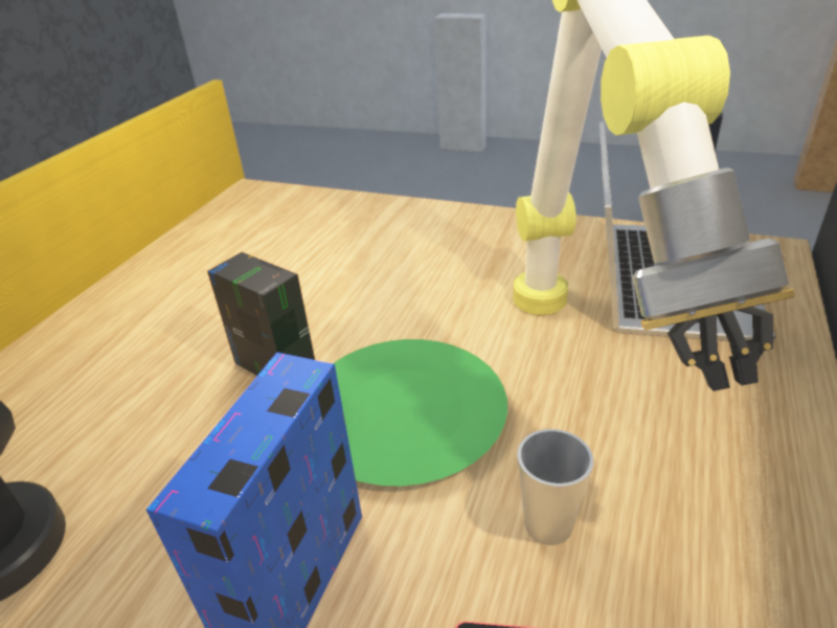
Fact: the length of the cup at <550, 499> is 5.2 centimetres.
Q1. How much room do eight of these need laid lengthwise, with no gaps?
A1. 41.6 centimetres.

